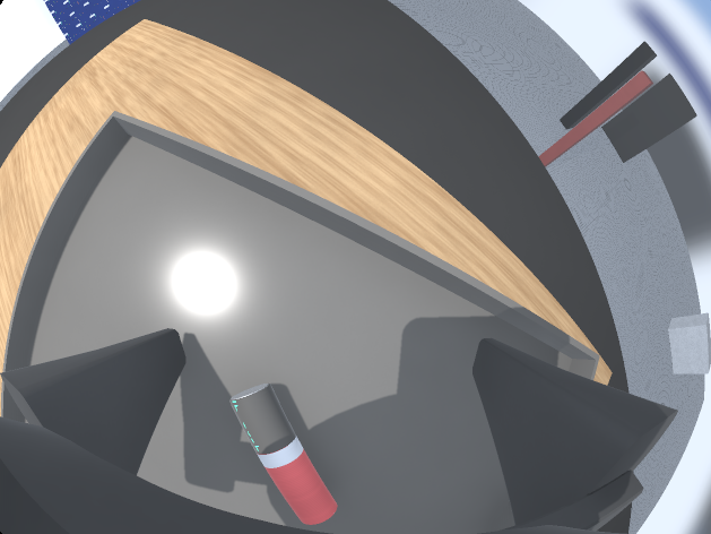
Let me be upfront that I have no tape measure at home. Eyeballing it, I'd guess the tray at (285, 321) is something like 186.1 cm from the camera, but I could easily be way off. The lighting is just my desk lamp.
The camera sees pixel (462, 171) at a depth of 11.3 cm.
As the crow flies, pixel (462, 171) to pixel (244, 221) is 9.4 cm.
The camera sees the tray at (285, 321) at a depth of 8.7 cm.
